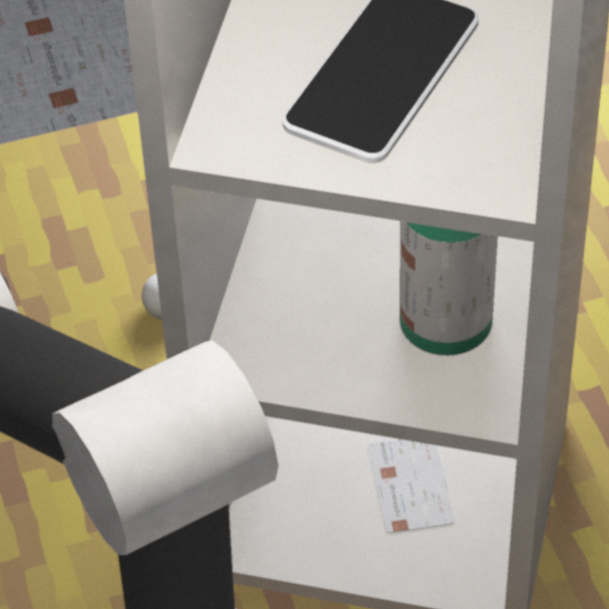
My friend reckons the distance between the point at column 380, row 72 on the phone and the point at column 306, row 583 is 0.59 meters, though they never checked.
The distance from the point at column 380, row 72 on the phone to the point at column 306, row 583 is 0.46 meters.
